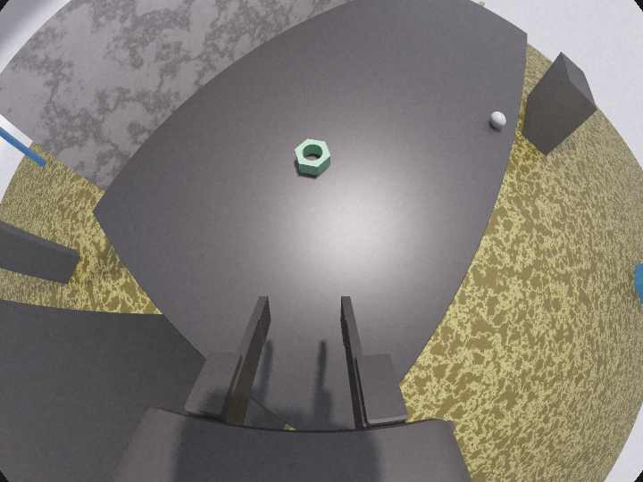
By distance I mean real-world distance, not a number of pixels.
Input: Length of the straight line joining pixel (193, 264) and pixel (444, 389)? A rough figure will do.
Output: 118 centimetres.
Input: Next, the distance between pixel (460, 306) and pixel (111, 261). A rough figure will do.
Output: 193 centimetres.
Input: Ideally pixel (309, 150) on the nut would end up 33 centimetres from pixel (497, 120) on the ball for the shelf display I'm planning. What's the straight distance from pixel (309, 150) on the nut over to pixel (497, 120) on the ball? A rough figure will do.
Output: 32 centimetres.
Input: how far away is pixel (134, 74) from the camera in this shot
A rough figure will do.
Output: 36 centimetres.
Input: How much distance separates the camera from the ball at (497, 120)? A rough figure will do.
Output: 30 centimetres.
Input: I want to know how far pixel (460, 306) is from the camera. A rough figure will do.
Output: 101 centimetres.
